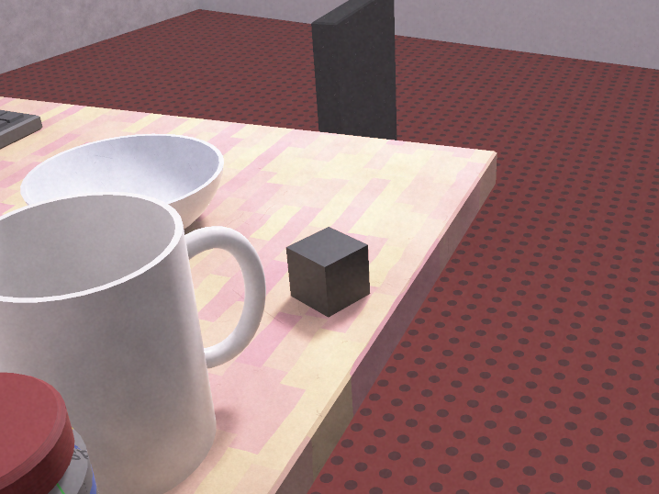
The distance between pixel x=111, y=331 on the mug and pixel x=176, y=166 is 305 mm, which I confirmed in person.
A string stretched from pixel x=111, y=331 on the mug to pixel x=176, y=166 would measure 305 mm.
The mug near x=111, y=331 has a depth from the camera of 301 mm.
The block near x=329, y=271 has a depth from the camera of 440 mm.
